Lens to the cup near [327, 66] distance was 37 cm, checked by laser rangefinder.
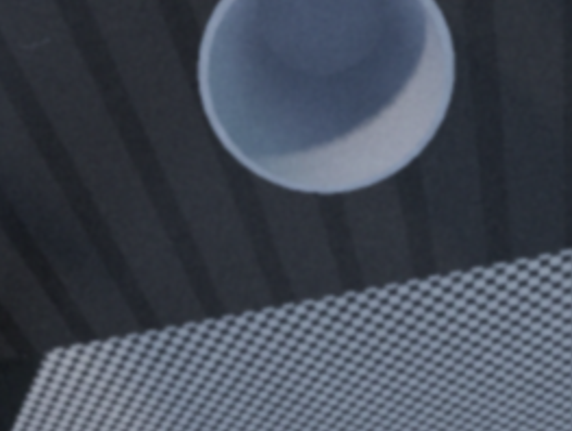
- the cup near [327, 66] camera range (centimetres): 37
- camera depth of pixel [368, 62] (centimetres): 36.1
